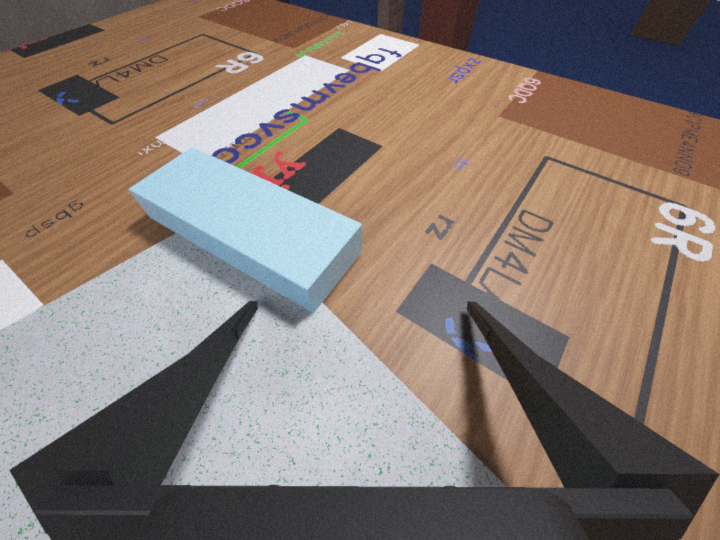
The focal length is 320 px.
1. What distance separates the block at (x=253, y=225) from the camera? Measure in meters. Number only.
0.163
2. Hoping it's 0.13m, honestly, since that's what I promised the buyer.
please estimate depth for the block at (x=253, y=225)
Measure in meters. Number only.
0.163
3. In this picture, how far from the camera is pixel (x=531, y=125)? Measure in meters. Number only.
0.258
